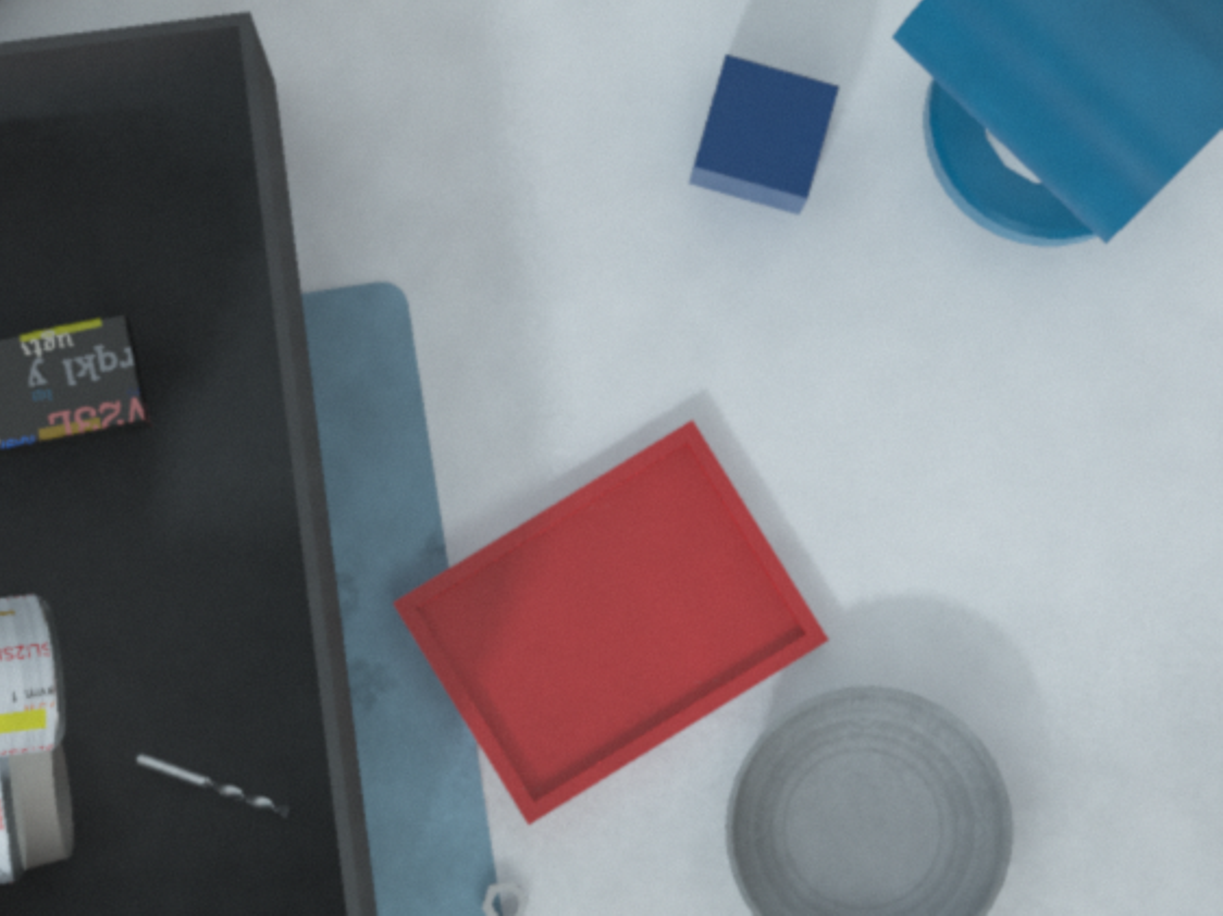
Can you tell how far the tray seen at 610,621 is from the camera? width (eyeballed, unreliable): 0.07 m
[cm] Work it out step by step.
True size ≈ 16.1 cm
Edge pixels: (462, 713), (760, 530)
Apparent size = √((760 - 462)² + (713 - 530)²) = 350 px
Focal length ≈ 3790 px
Distance = focal length × true size / apparent size = 3790 × 16.1 / 350 = 174.3 cm
